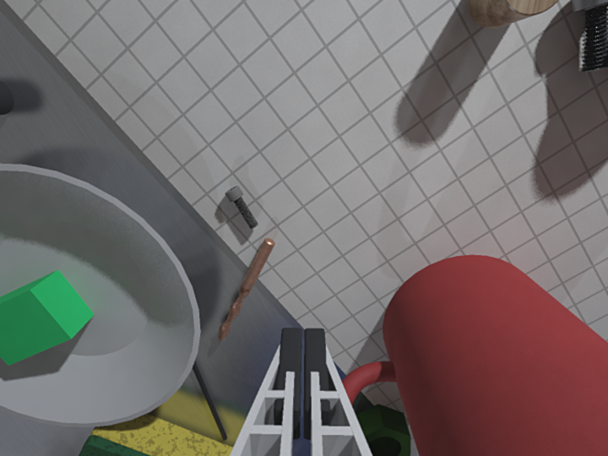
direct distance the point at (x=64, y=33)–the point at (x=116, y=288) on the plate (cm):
12.5
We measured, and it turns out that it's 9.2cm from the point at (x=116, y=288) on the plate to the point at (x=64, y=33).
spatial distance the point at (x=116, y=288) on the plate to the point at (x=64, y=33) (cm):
9.2
